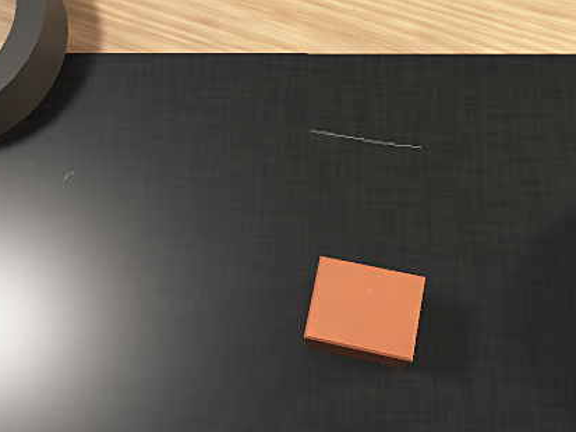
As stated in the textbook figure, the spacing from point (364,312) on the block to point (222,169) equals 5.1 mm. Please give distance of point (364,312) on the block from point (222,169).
It looks closer to 87 mm, so I'd double-check that 5.1 mm.
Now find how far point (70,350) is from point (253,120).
It's about 113 mm.
